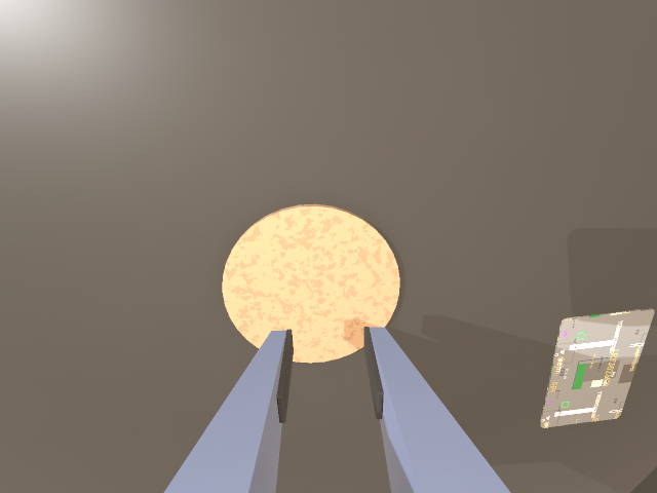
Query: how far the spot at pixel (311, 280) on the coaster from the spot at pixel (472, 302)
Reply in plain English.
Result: 88 mm or so.
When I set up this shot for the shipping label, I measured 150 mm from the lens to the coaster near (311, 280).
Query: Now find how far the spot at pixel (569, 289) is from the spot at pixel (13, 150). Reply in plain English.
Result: I get 256 mm.
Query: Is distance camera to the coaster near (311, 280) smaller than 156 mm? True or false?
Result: True
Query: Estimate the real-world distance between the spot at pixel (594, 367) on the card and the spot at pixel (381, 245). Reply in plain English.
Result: It comes to 152 mm.
